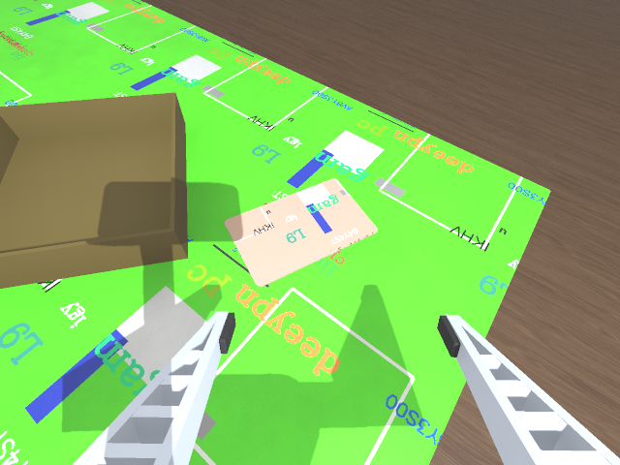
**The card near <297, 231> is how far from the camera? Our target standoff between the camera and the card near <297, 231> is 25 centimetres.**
21 centimetres.

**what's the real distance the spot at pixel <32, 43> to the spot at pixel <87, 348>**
34.2 centimetres.

